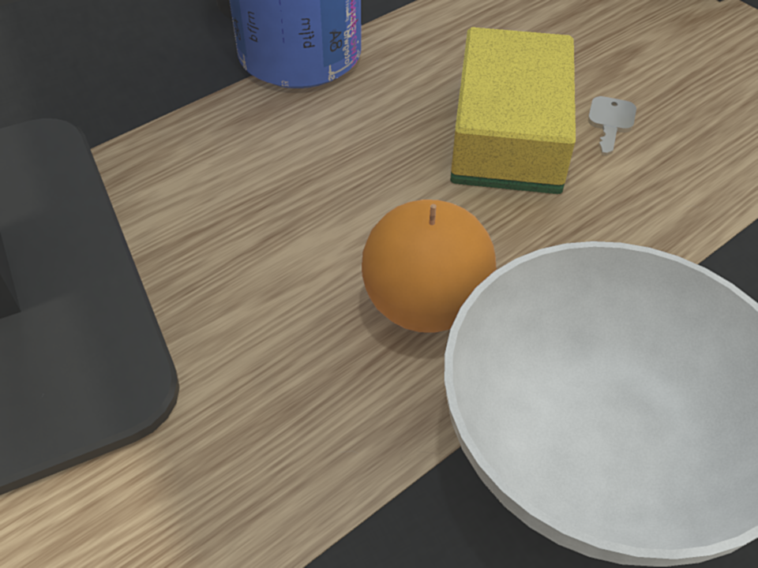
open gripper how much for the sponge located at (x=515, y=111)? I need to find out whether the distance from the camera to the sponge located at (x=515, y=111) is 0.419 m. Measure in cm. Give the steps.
Depth: about 42.0 cm
Edges: (458, 104), (575, 116)
Size in the image = sqrt((575 - 458)^2 + (116 - 104)^2) = 118 px
Focal length: about 810 px
Actual size = depth * size in the image / focal length = 42.0 * 118 / 810 = 6.1 cm
